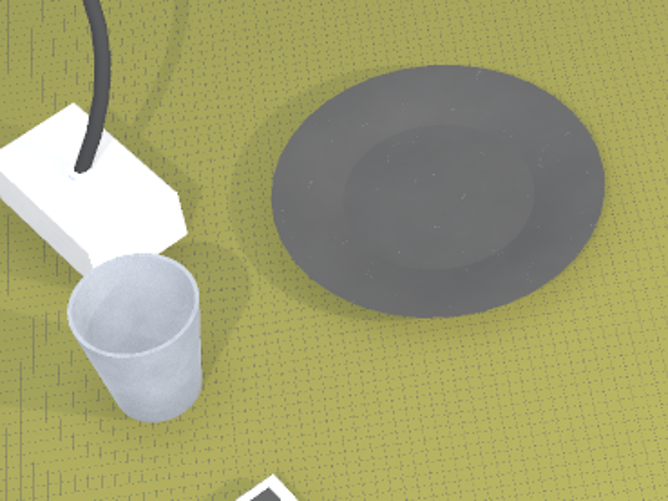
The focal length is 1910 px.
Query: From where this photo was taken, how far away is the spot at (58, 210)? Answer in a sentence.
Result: The camera is 1.42 m from the spot at (58, 210).
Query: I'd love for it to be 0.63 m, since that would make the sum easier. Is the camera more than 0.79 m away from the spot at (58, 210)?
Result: yes
